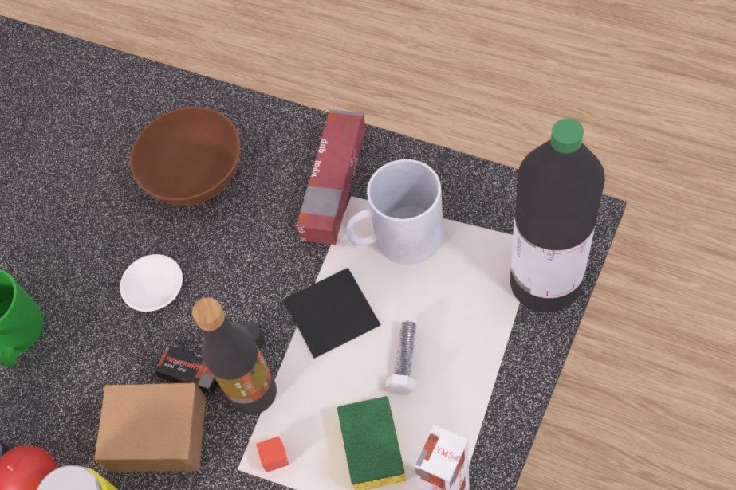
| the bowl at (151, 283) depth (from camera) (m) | 1.25 |
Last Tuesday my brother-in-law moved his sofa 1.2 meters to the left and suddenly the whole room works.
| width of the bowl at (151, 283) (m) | 0.08 |
